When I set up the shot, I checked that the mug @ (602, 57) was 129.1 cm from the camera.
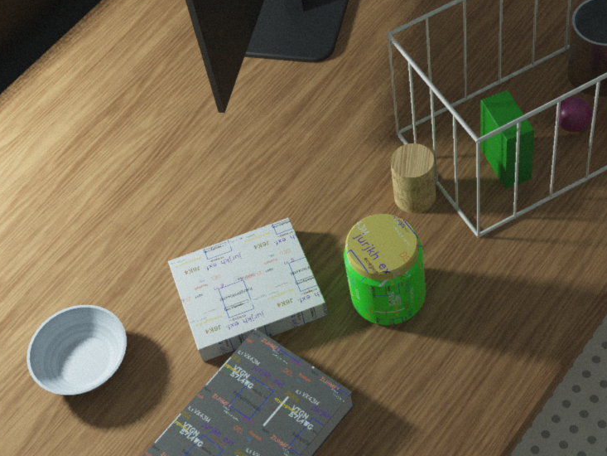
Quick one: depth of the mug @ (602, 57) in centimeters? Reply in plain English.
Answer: The stated value is 129.1 cm.
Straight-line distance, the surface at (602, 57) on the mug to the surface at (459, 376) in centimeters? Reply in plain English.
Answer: It comes to 41.5 cm.
